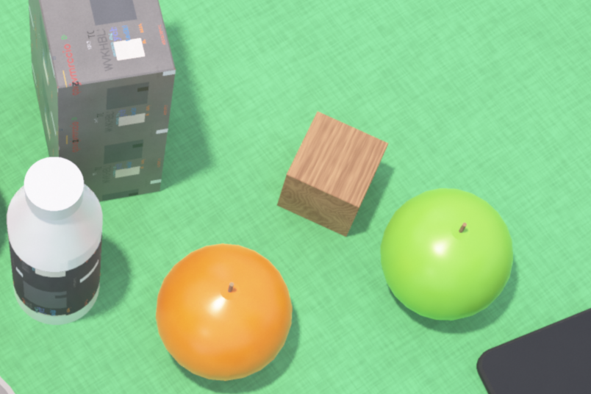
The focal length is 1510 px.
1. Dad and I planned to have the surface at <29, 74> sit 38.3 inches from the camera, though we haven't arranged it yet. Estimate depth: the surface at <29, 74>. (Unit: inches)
It's roughly 37.8 inches from the lens.
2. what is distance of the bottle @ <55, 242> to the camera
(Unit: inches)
About 31.2 inches.
